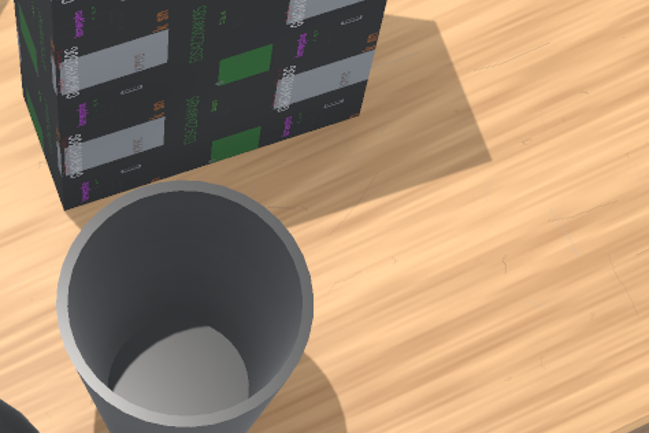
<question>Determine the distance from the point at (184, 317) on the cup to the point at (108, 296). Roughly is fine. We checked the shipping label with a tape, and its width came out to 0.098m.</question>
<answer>0.05m.</answer>
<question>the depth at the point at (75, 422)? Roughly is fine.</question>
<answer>0.79m.</answer>
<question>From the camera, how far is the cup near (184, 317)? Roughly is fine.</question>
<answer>0.79m.</answer>
